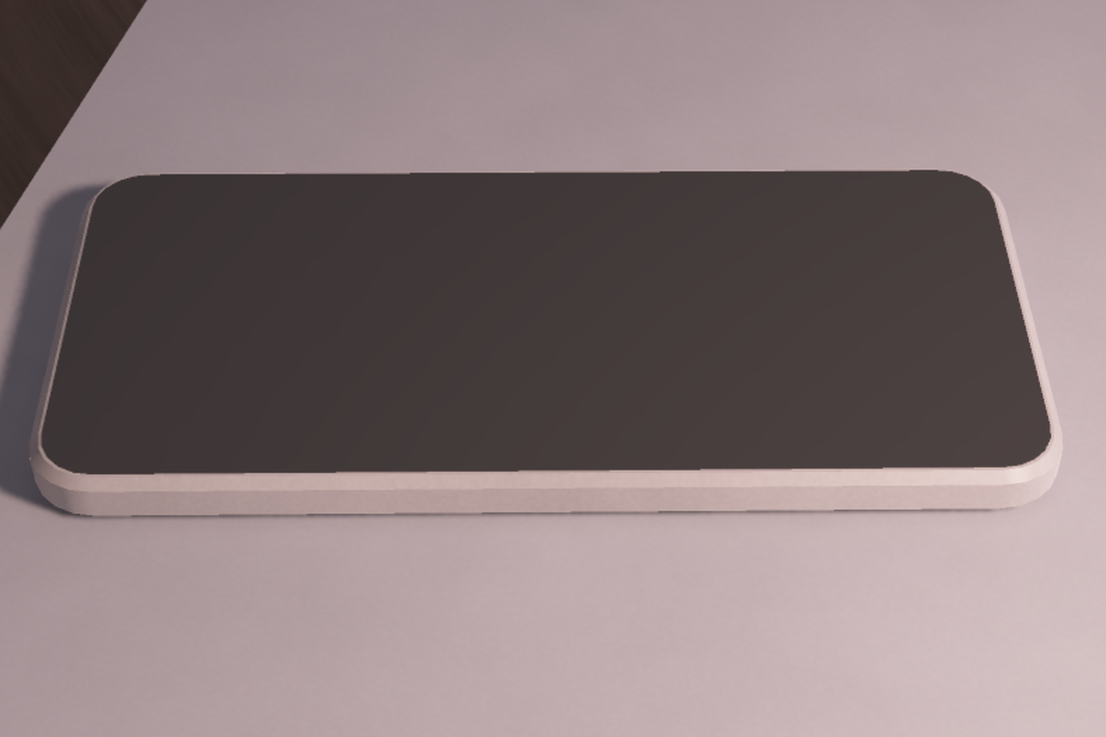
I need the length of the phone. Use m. 0.151 m
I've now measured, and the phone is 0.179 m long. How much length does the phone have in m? 0.179 m
